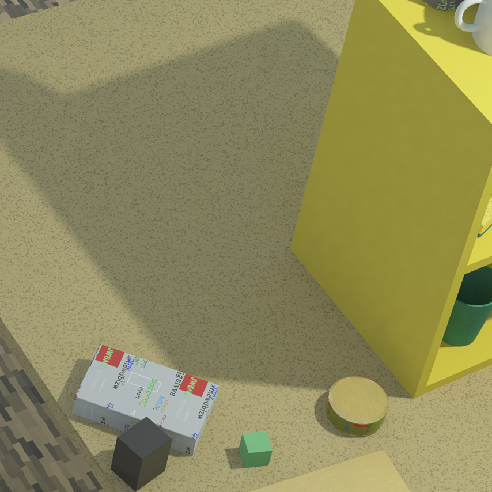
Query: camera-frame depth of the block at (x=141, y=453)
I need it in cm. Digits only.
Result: 338
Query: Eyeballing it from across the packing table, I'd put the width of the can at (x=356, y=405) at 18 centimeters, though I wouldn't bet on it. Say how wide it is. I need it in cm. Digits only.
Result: 8
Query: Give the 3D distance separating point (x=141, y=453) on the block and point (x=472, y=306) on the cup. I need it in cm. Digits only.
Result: 54
